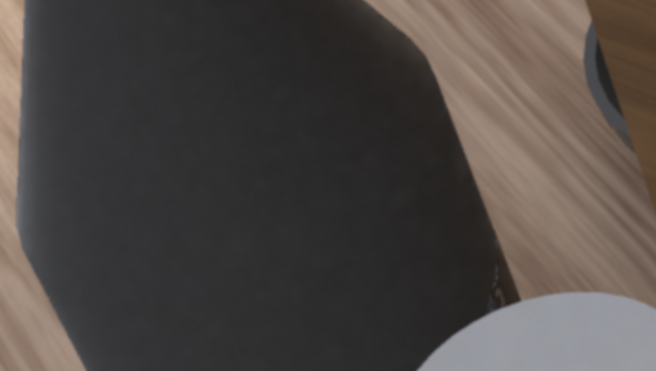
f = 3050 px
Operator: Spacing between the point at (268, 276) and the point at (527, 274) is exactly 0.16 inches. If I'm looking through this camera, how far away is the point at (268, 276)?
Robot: 19.2 inches.
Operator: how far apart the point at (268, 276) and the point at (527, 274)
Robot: 0.16 inches can't be right. It looks like about 10.6 inches.
